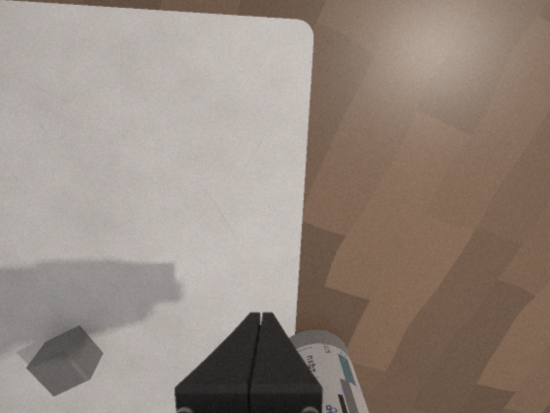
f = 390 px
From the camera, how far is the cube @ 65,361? 9.5 in.
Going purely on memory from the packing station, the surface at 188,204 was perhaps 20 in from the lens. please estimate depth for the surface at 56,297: 10.1 in.
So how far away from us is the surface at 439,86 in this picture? 8.9 in.
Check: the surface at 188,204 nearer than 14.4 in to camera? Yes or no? Yes.
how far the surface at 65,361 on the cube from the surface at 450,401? 11.3 in.
